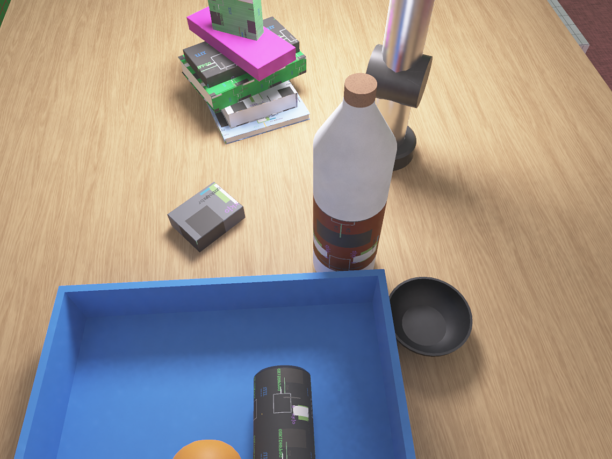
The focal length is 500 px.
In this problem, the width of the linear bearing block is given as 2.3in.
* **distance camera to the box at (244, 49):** 31.3in
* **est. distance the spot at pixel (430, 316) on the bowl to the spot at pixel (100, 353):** 16.8in
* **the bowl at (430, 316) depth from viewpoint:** 25.9in
